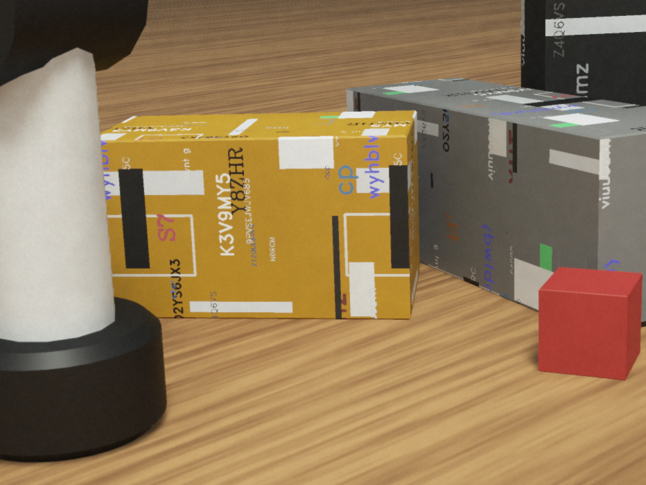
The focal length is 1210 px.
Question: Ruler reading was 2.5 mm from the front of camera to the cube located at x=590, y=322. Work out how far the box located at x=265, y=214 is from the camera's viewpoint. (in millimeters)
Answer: 485 mm.

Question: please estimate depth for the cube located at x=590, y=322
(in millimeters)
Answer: Roughly 415 mm. The 2.5 mm figure must have the wrong number or unit.

